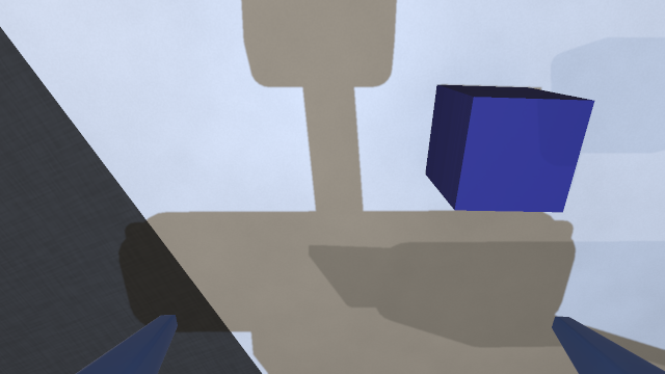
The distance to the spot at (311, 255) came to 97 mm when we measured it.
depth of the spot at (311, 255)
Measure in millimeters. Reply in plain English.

97 mm.

